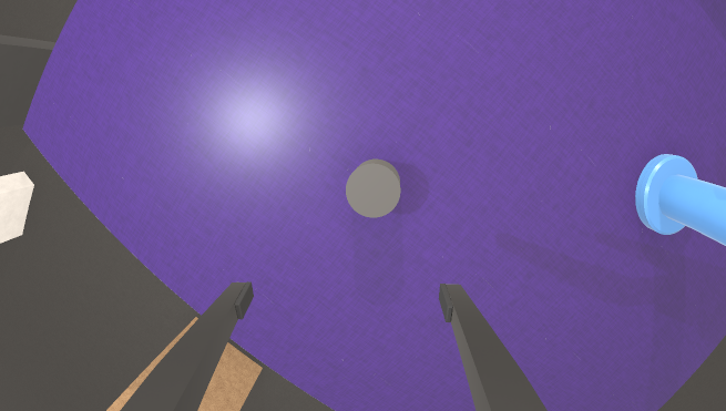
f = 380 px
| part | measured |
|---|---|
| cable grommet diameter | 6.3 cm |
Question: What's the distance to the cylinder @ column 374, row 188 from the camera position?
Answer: 32 cm

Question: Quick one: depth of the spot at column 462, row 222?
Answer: 36.2 cm

